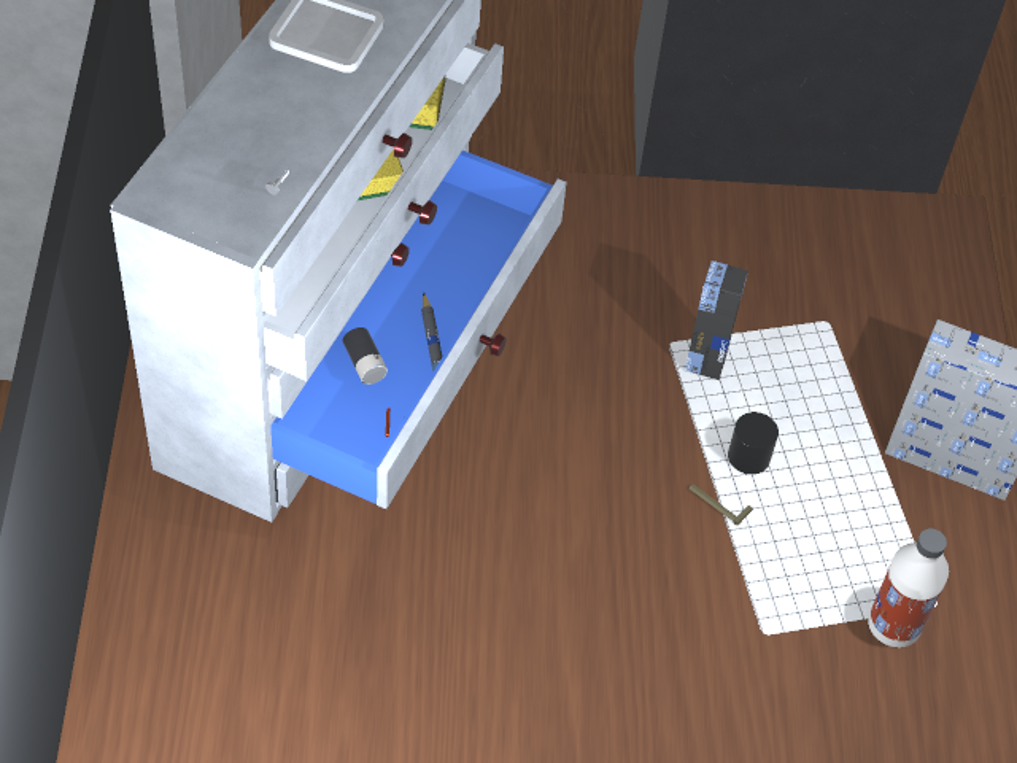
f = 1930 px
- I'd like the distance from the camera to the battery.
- 2.24 m
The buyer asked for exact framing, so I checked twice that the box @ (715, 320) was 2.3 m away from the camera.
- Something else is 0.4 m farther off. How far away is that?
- 2.7 m
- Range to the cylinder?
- 2.27 m
